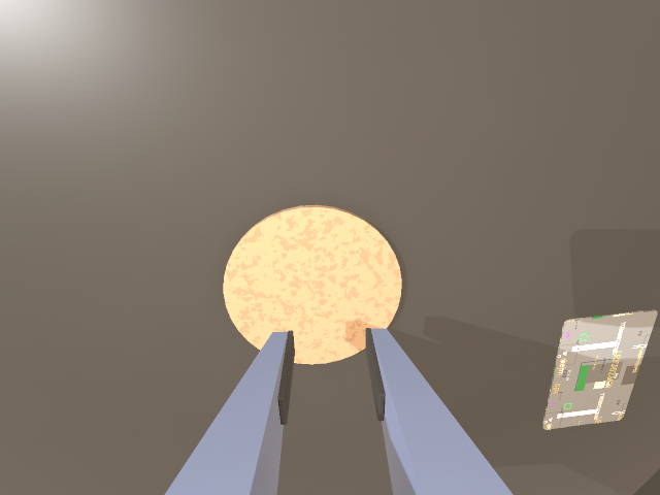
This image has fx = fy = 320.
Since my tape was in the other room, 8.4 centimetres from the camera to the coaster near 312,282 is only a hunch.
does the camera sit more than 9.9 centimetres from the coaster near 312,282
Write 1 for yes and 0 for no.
1
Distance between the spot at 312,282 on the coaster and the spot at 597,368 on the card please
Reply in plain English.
I'd say 18.3 centimetres.
